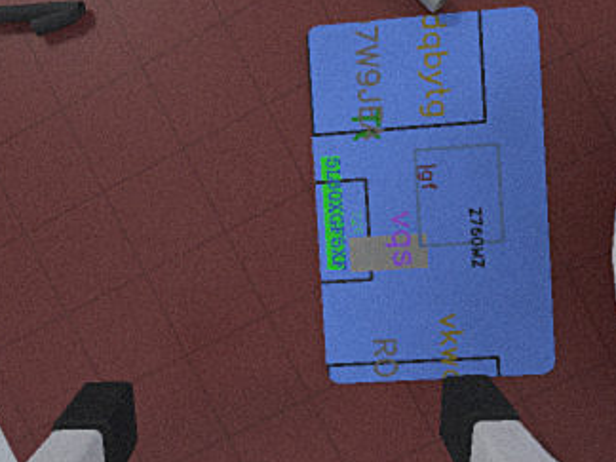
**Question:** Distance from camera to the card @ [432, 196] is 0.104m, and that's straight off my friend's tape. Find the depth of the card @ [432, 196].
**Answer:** 0.104m

